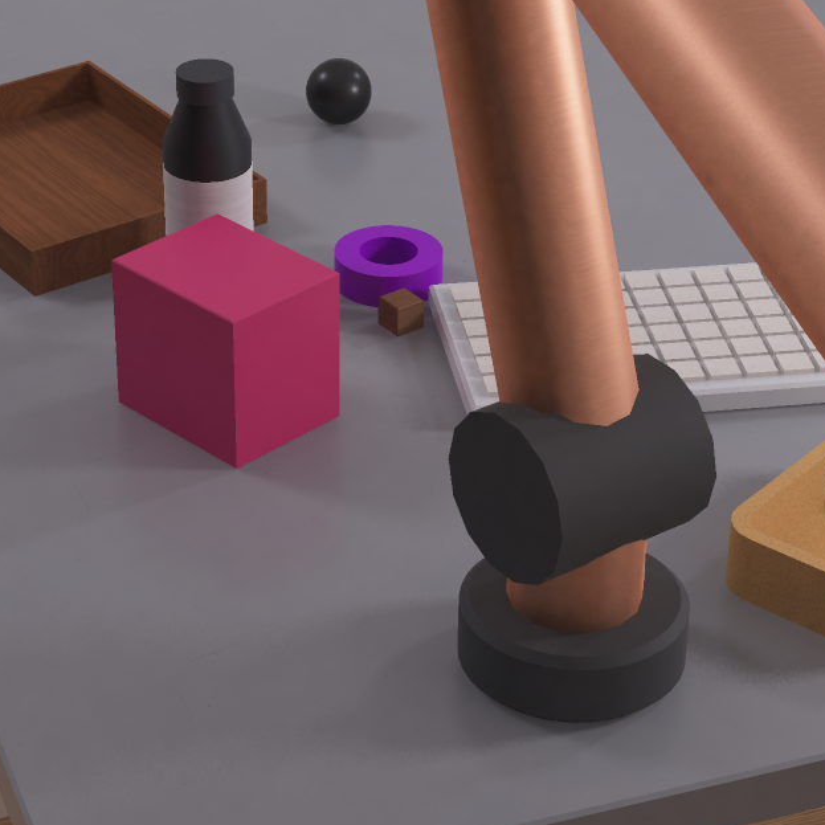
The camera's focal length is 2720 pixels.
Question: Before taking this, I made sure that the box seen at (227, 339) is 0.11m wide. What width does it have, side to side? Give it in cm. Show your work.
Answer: True size = 11.0 cm (as stated)
So the width is 11.0 cm.
